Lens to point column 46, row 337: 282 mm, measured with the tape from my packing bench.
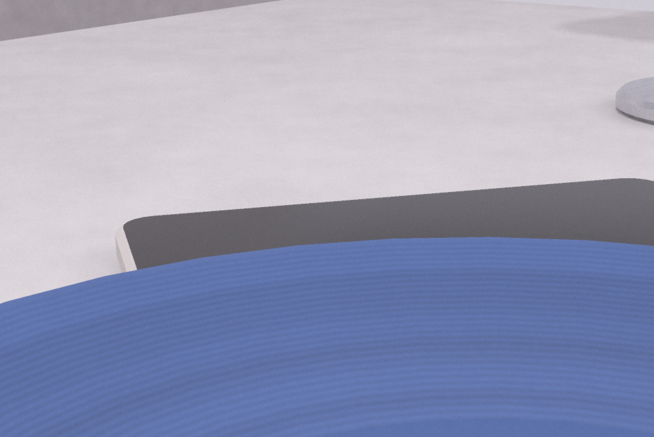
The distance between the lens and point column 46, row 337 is 282 mm.
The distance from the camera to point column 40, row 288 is 388 mm.
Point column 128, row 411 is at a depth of 268 mm.
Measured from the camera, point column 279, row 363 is 291 mm away.
